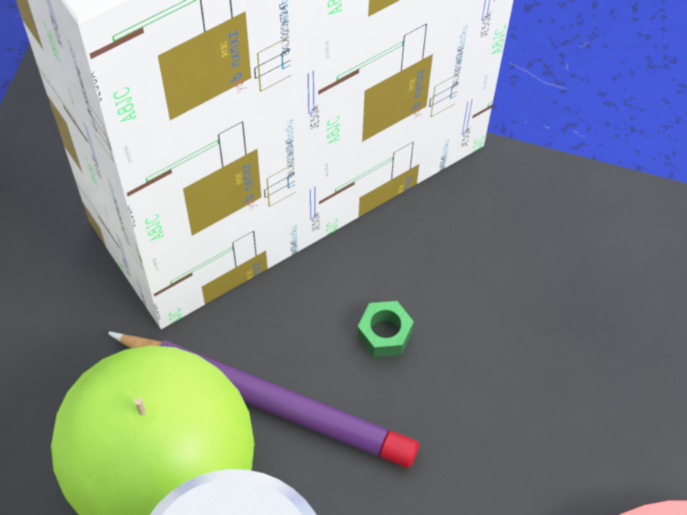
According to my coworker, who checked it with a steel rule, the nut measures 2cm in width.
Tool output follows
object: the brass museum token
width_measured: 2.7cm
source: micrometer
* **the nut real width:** 2cm.
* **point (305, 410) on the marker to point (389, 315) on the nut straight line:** 5cm.
